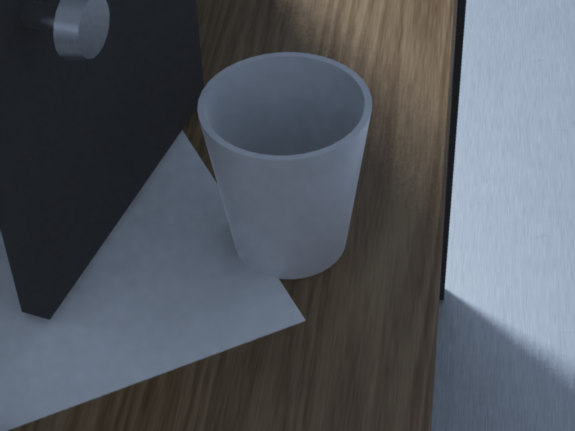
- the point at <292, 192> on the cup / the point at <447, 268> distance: 103 centimeters
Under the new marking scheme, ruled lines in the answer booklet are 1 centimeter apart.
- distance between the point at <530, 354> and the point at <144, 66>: 94 centimeters
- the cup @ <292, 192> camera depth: 52 centimeters
